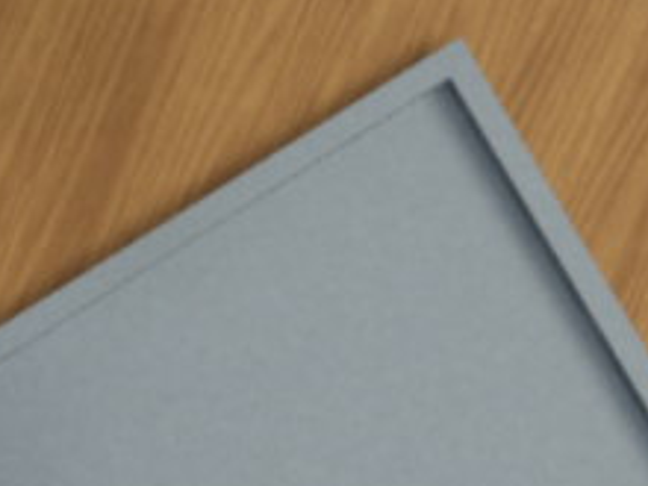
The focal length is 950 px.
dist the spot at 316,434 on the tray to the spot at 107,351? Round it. 6 centimetres
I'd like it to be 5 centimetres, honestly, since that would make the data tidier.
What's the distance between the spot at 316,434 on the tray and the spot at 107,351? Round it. 6 centimetres
